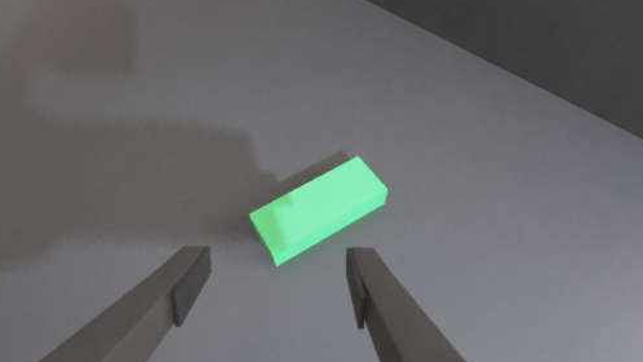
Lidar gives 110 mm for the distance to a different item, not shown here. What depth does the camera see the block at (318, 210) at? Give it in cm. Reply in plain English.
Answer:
Its depth is about 20 centimeters.
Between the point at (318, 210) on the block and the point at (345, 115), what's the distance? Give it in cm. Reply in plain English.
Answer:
I get 9.1 centimeters.
